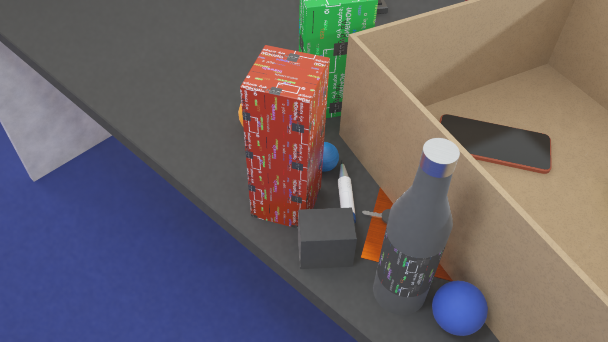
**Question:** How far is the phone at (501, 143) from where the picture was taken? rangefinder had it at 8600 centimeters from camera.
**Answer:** That 8600 centimeters doesn't fit this picture. I'd estimate 77.2 centimeters.

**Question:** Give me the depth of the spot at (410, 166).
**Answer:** About 63.8 centimeters.

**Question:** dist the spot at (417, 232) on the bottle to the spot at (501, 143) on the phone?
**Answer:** About 33.8 centimeters.

